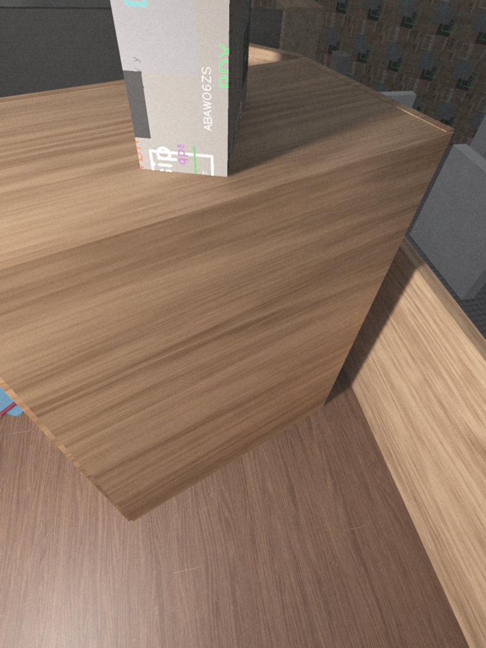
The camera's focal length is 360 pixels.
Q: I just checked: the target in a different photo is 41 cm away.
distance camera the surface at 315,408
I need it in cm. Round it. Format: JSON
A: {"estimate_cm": 72}
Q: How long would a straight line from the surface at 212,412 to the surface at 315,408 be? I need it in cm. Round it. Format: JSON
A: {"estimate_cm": 32}
